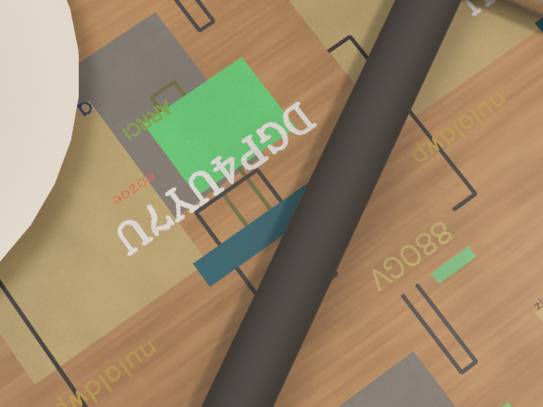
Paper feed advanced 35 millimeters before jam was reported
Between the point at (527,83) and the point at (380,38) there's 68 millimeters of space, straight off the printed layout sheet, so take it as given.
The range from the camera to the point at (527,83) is 566 millimeters.
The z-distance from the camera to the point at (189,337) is 534 millimeters.
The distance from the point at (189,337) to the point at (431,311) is 98 millimeters.
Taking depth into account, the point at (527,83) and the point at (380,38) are 68 millimeters apart.
